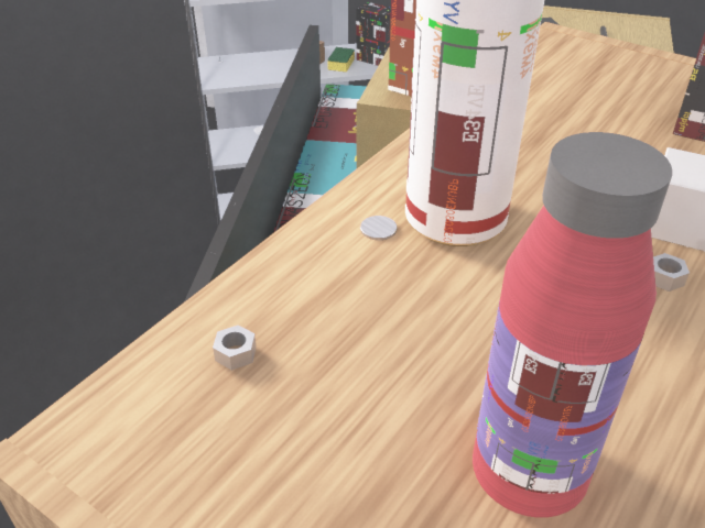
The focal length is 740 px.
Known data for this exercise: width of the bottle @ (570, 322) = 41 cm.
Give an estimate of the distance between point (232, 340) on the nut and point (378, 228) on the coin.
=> About 104 mm
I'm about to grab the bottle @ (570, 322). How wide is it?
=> That 41 cm doesn't fit this picture. I'd estimate 41 mm.
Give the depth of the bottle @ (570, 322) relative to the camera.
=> About 198 mm
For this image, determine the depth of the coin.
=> About 380 mm
